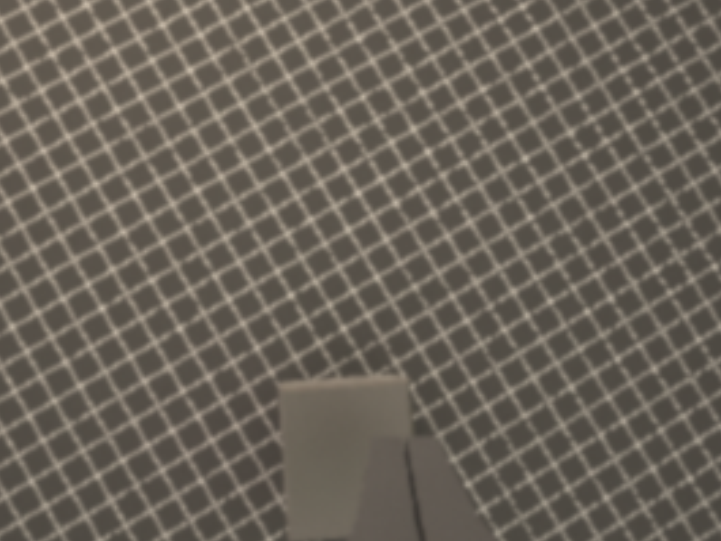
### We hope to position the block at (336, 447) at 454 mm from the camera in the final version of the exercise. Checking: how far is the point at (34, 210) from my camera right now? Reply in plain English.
Depth: 298 mm.

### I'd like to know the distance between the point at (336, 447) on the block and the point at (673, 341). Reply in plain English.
Looks like 166 mm.

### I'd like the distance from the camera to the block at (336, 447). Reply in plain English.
The block at (336, 447) sits about 234 mm away.

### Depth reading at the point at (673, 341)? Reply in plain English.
Approximately 313 mm.

